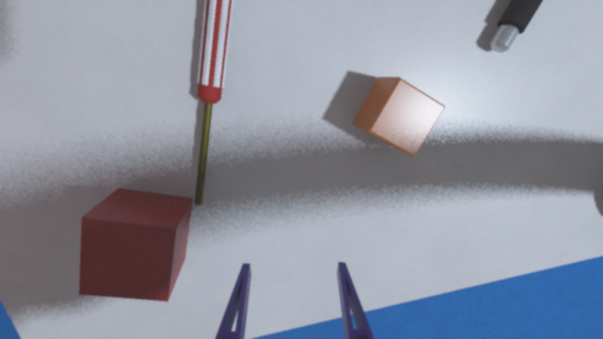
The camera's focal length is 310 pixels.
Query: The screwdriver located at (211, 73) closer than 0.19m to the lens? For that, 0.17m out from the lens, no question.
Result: yes
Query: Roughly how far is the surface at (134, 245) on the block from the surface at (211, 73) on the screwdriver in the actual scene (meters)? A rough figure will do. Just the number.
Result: 0.1
